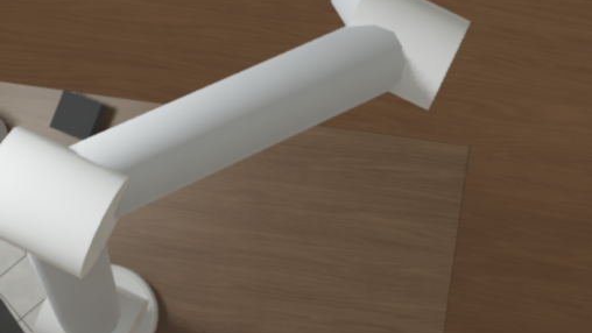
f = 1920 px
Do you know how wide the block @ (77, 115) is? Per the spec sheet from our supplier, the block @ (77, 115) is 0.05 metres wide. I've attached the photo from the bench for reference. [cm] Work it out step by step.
Real size = 5.0 cm (your figure)
There's nothing to calculate: the width is 5.0 cm.
